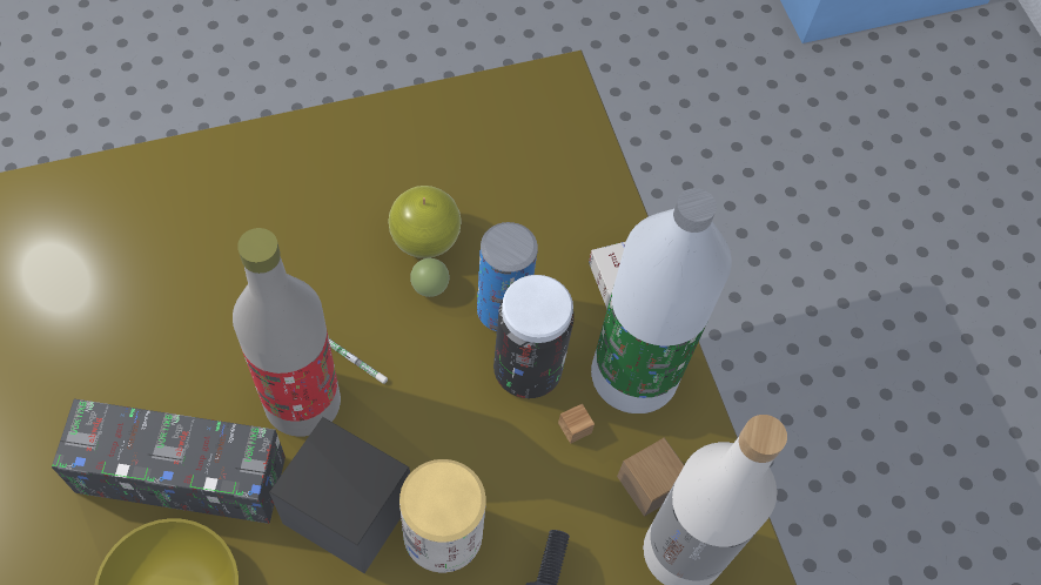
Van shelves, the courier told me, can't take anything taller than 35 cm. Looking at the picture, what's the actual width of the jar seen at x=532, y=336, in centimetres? 6.5 cm
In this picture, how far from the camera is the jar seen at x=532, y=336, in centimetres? 101.2 cm
